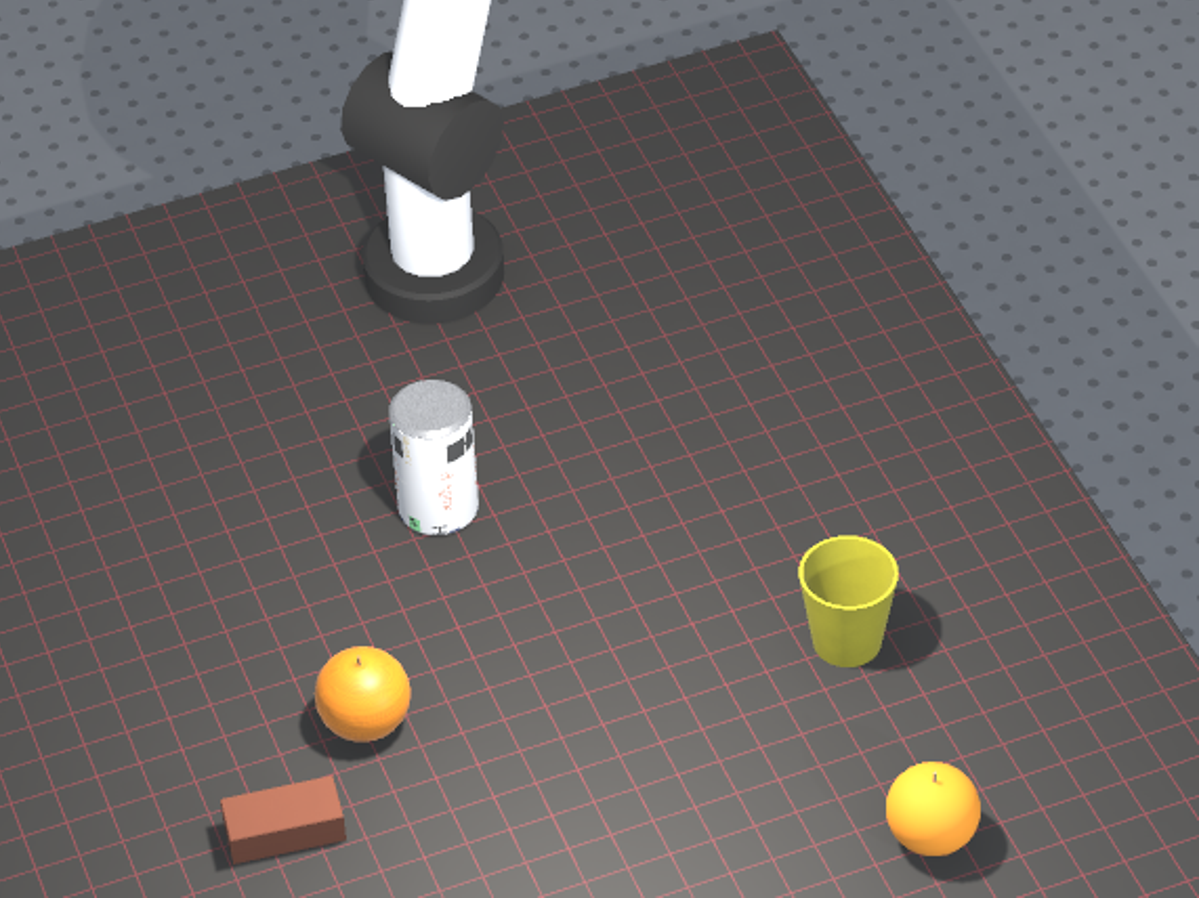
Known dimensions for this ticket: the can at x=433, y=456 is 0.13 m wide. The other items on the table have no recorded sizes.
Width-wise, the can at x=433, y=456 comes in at 0.13 m.
